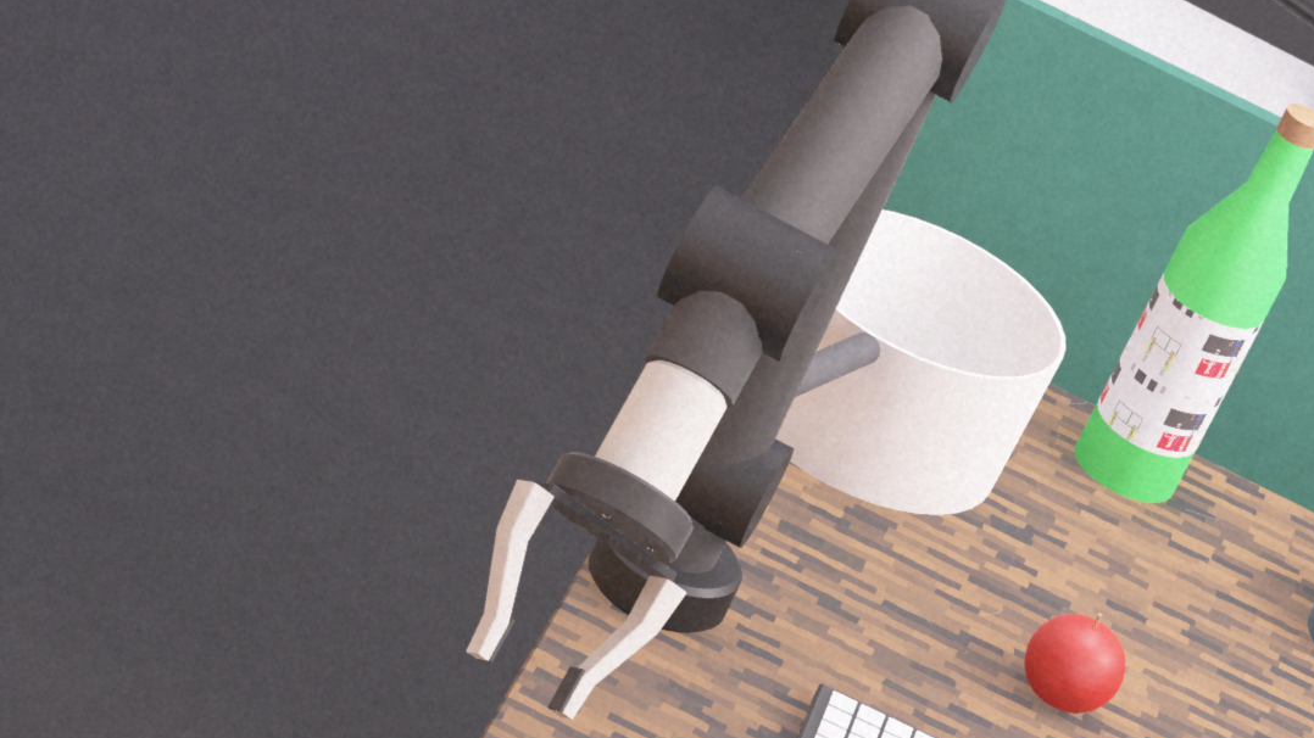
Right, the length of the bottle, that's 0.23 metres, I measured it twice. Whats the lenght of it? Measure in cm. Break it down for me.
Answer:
Physical size ≈ 23.0 cm (given)
No estimate is needed, so the answer is 23.0 cm.
